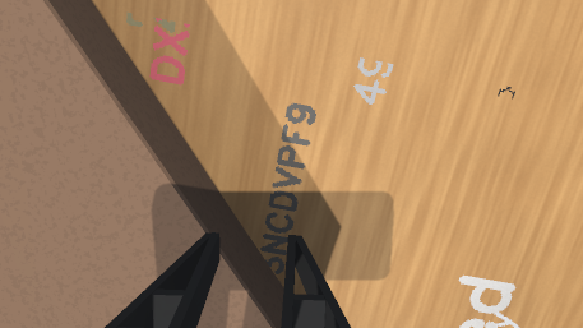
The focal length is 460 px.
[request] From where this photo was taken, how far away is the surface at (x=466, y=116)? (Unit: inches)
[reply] 5.9 inches
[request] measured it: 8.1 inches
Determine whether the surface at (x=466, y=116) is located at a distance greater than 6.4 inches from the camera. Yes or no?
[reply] Yes
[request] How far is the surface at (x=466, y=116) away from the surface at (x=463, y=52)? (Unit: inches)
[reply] 1.1 inches
